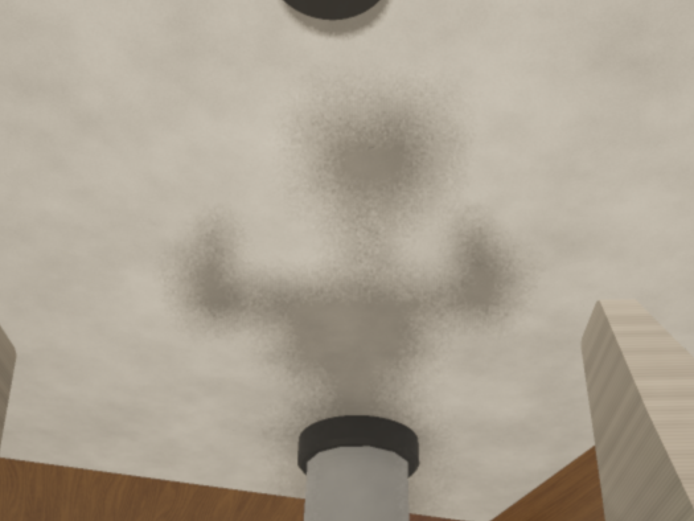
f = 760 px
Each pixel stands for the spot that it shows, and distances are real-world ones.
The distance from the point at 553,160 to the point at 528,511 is 234.5 centimetres.
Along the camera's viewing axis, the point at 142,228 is 38.1 centimetres out.
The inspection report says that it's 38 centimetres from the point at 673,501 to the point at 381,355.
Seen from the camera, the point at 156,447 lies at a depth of 59.3 centimetres.
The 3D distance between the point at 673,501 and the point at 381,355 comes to 38 centimetres.
